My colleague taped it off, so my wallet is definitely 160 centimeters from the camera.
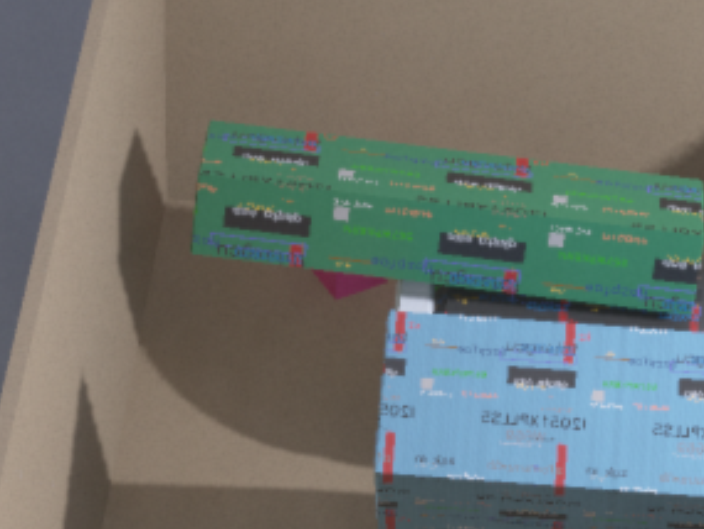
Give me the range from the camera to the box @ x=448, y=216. ~158 centimeters
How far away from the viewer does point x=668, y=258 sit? ~158 centimeters
